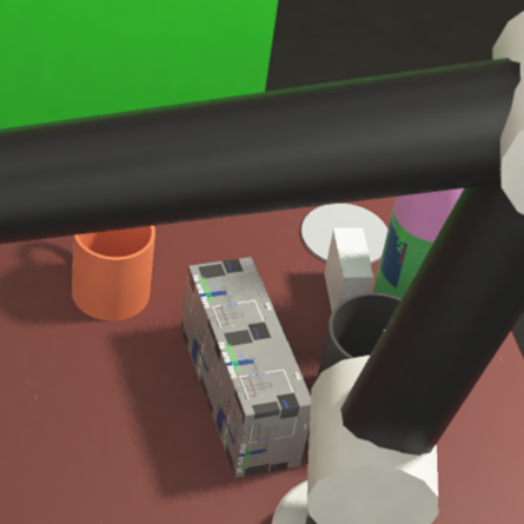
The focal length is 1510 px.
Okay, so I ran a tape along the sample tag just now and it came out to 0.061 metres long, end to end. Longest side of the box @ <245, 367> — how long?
Approximately 0.2 metres.

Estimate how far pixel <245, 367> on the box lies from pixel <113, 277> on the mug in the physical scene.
Approximately 0.18 metres.

